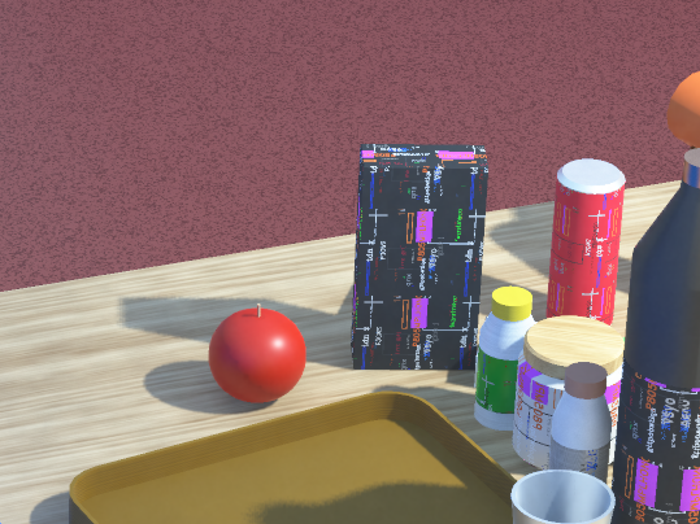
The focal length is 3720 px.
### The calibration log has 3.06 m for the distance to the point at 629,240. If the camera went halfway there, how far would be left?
1.53 m.

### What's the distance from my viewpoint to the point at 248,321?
~2.78 m.

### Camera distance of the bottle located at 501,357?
~2.76 m.

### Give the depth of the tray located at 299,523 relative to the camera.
~2.66 m.

